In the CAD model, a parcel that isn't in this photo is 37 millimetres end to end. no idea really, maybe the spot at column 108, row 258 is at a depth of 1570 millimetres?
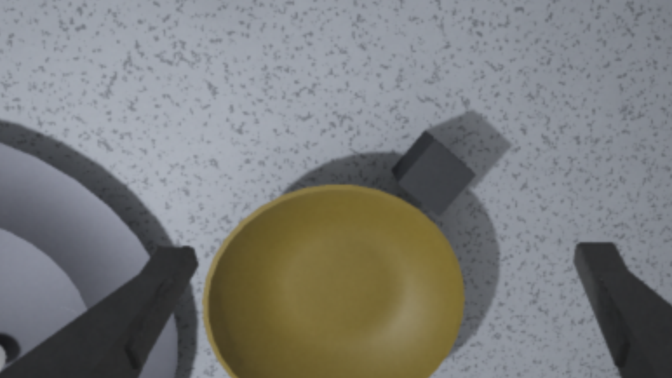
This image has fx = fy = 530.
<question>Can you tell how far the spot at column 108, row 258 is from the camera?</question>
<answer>about 324 millimetres</answer>
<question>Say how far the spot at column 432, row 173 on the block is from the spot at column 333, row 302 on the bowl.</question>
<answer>about 112 millimetres</answer>
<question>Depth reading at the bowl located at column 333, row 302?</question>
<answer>about 342 millimetres</answer>
